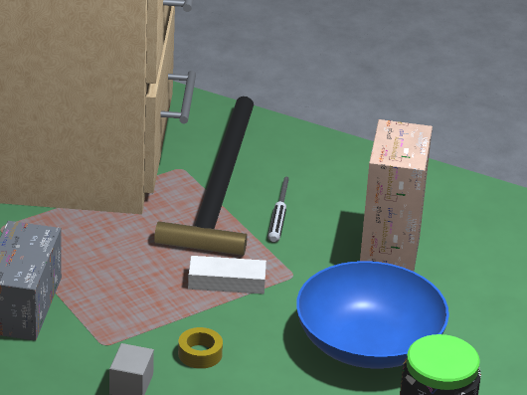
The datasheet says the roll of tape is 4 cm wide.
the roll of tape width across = 4 cm
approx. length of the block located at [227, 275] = 7 cm
